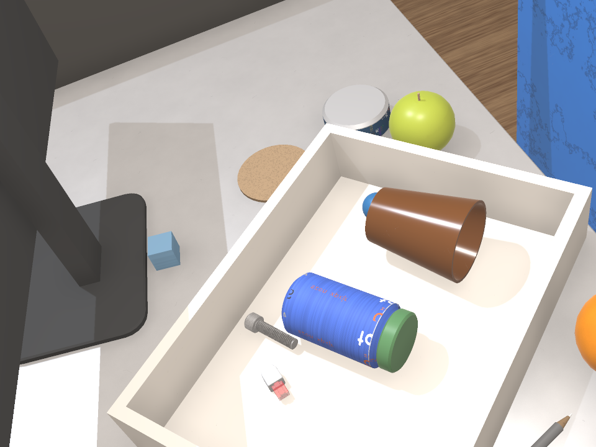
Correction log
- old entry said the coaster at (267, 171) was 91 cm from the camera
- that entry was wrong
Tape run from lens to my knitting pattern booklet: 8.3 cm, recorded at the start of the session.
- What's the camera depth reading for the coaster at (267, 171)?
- 91.6 cm
